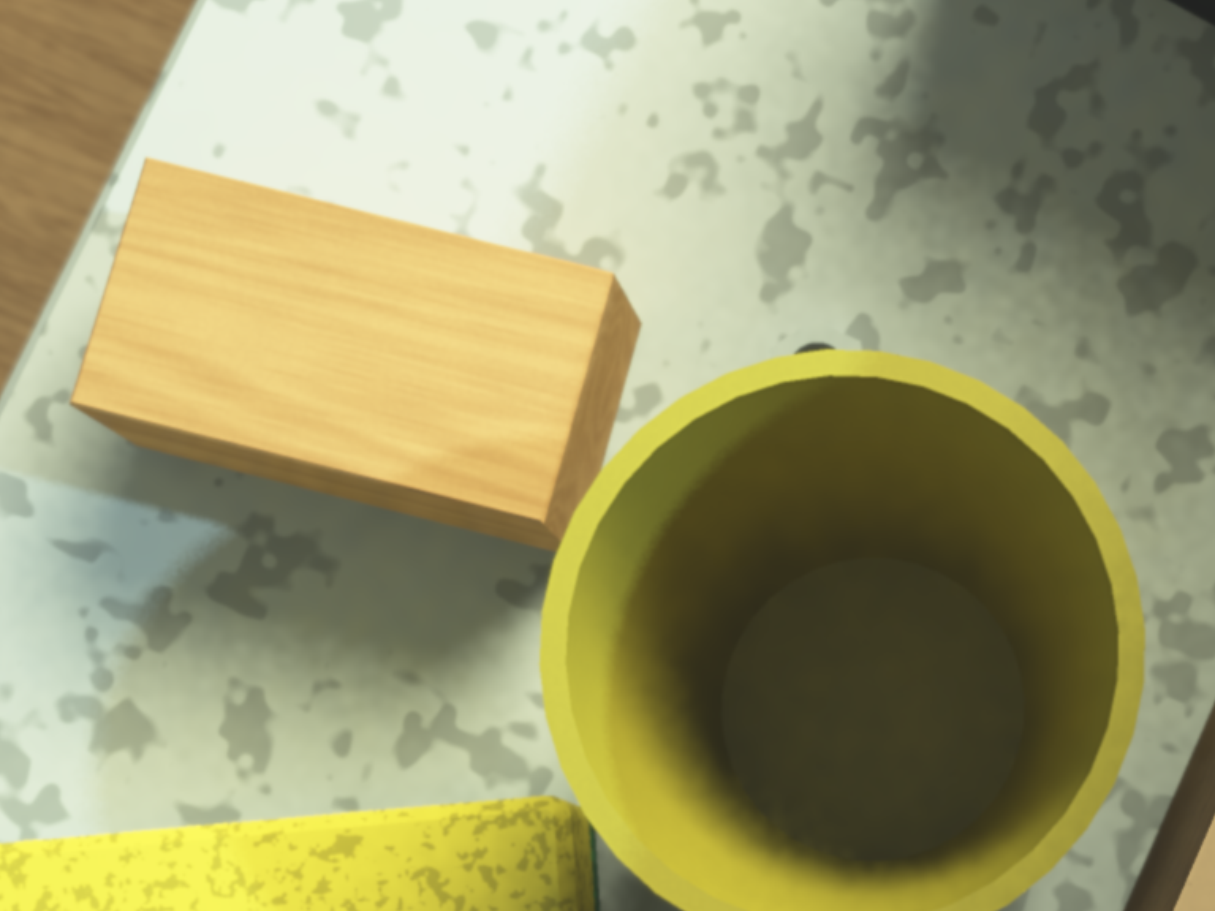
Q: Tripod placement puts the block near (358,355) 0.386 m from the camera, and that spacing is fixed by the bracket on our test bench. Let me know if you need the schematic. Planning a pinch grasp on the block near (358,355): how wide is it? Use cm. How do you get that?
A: Depth ~ 38.6 cm (your figure)
Opposite edges: (323, 492), (392, 218)
Apparent size = sqrt((392 - 323)**2 + (492 - 218)**2) = 283 px
Focal length ~ 3310 px
Physical size = depth * apparent size / focal length = 38.6 * 283 / 3310 = 3.3 cm
